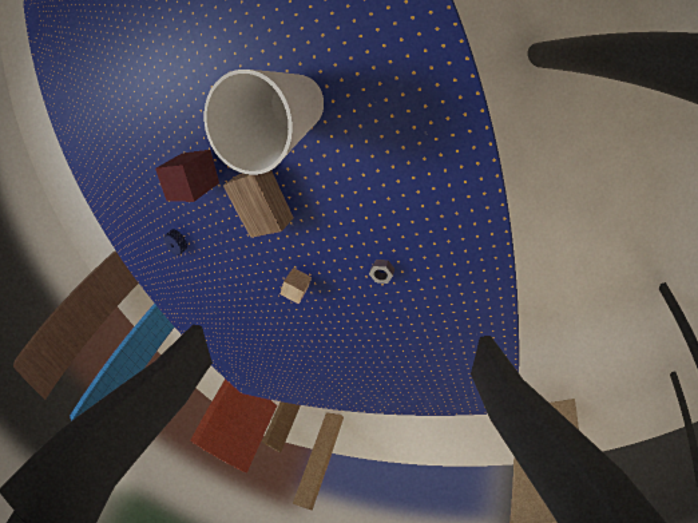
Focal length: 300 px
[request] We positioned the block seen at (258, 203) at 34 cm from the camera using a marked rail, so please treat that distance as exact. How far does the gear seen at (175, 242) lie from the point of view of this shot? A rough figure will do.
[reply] Approximately 47 cm
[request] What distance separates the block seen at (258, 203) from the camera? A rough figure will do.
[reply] 34 cm
